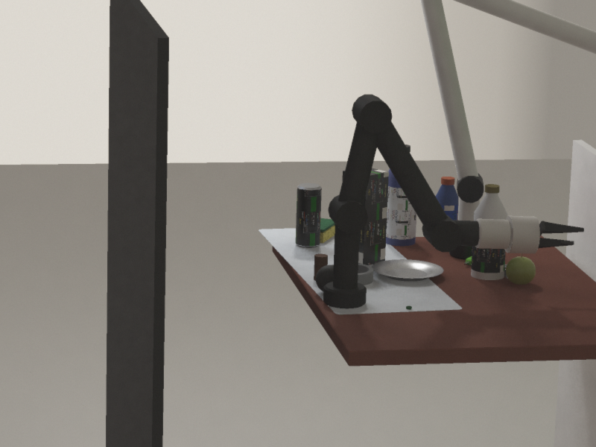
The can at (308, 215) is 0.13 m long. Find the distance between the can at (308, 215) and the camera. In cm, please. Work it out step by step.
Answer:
Actual size ~ 13.0 cm (from the question)
Edges: (307, 247), (309, 183)
Size in pixels = sqrt((309 - 307)**2 + (247 - 183)**2) = 64 px
Focal length ~ 2140 px
Distance = focal length * actual size / size in pixels = 2140 * 13.0 / 64 = 434.7 cm
